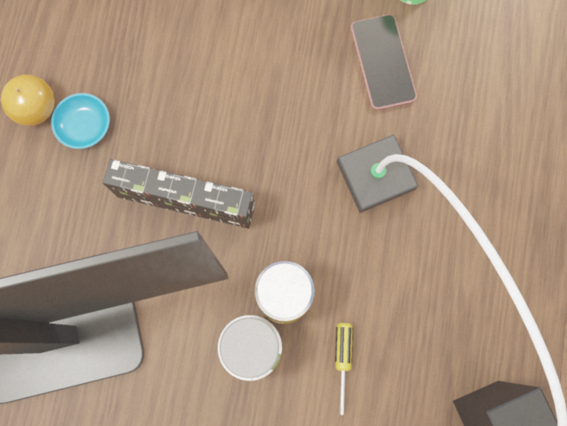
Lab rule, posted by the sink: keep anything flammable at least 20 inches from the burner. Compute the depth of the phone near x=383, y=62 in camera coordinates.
39.1 inches
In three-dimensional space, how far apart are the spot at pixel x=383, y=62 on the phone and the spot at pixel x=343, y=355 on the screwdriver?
17 inches
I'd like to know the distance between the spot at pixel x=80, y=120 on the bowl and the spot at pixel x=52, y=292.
17.5 inches
